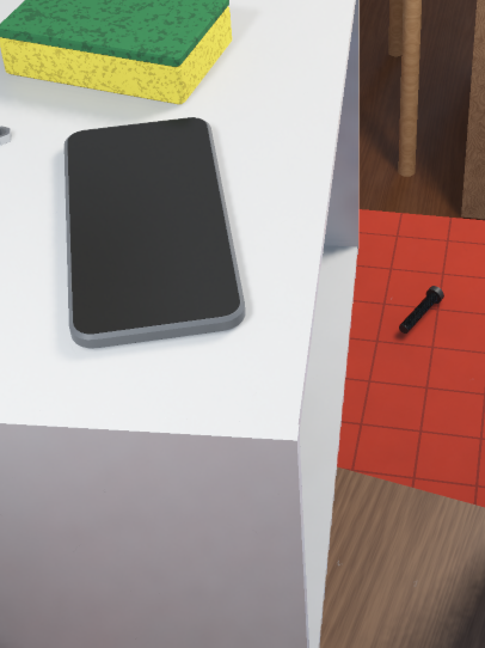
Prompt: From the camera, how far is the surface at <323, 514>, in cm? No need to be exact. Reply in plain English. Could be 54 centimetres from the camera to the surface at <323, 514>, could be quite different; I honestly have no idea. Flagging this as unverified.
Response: 73 centimetres or so.

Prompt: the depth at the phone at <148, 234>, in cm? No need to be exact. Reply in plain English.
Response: It's roughly 56 centimetres from the lens.

